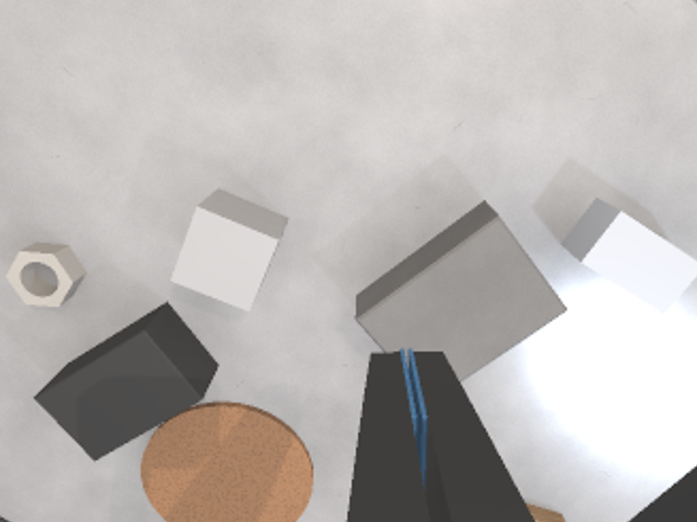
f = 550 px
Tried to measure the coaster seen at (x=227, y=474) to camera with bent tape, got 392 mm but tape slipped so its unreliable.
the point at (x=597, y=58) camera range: 228 mm
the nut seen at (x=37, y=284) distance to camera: 262 mm
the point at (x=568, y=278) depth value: 260 mm
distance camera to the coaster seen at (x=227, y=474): 297 mm
